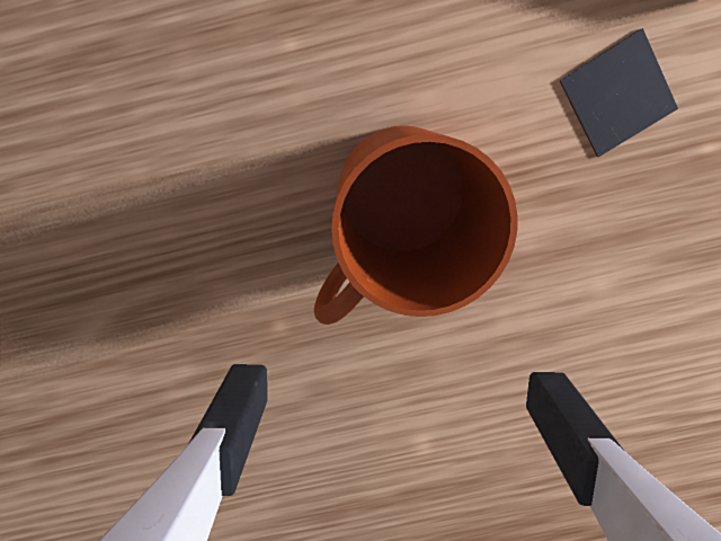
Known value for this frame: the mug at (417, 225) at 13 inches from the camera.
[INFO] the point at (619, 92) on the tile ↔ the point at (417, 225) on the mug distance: 5 inches.
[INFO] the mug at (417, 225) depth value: 13 inches.
